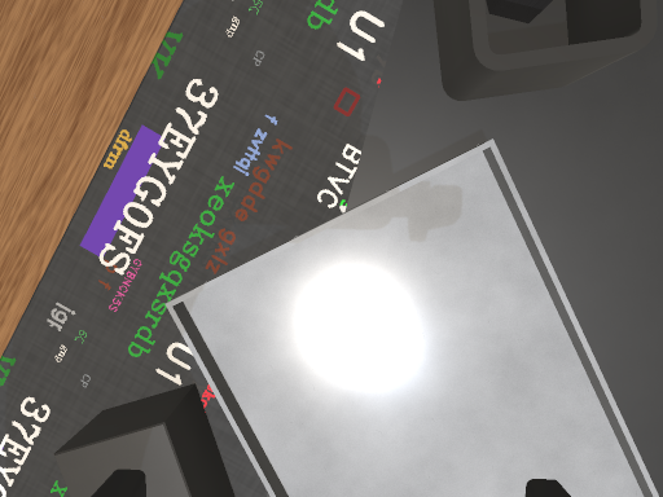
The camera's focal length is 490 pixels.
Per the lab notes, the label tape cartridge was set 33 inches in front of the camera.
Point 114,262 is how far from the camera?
roughly 11.5 inches
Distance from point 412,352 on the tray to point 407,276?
roughly 1.8 inches
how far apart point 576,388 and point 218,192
roughly 9.5 inches
